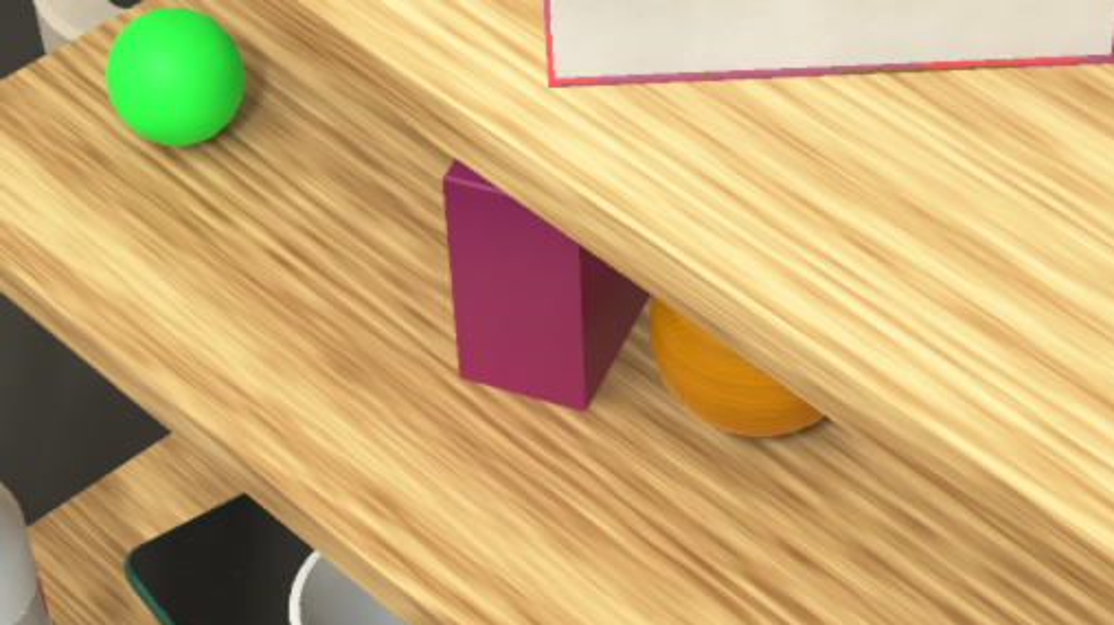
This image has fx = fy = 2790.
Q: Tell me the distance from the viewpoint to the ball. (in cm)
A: Estimated at 85.4 cm.
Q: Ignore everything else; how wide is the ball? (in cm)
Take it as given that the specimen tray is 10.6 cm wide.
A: 4.1 cm wide.
